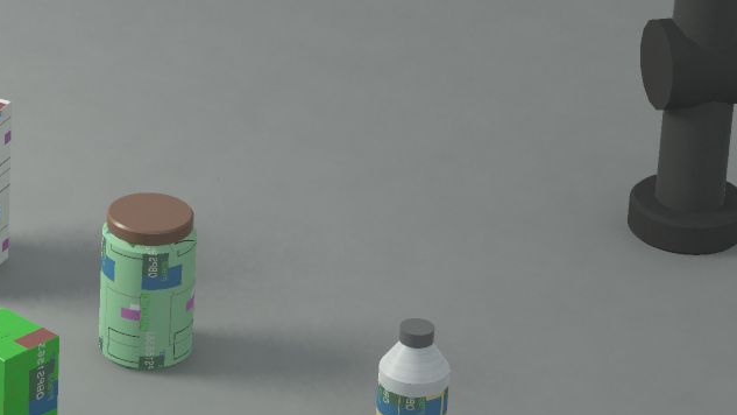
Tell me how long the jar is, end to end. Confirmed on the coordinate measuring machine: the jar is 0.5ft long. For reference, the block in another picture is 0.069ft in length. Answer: 0.5ft
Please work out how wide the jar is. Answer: approximately 0.3ft
